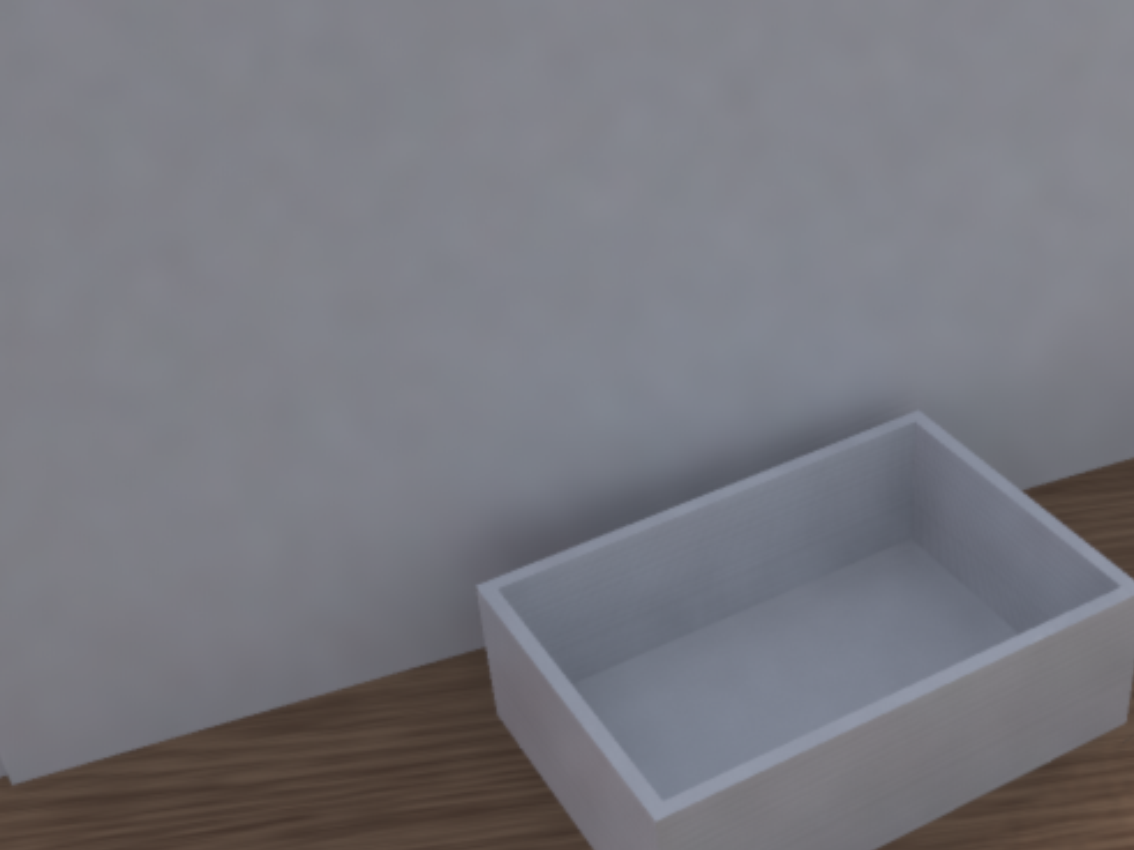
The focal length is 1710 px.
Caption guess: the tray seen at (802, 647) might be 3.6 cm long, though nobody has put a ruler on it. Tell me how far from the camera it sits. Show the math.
Actual size ~ 12.1 cm
Opposite edges: (547, 782), (1060, 522)
Apparent size = sqrt((1060 - 547)**2 + (782 - 522)**2) = 575 px
Depth = focal length * actual size / apparent size = 1710 * 12.1 / 575 = 36.0 cm
